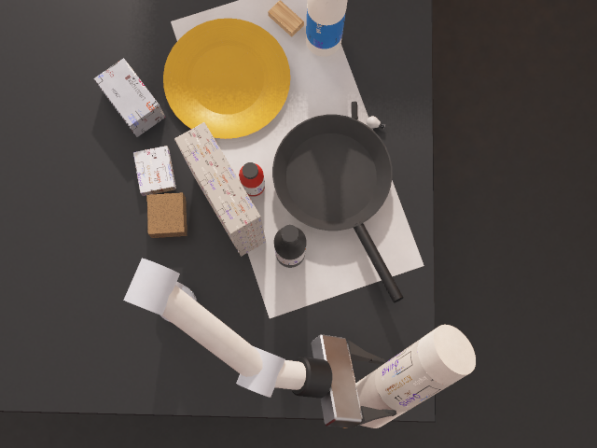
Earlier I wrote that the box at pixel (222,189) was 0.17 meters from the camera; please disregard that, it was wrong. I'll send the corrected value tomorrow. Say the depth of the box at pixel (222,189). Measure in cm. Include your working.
Physical span ~ 6.0 cm
Endpoints: (207, 197), (238, 179)
Apparent span = sqrt((238 - 207)**2 + (197 - 179)**2) = 36 px
Focal length ~ 760 px
Depth = focal length * physical span / apparent span = 760 * 6.0 / 36 = 126.7 cm
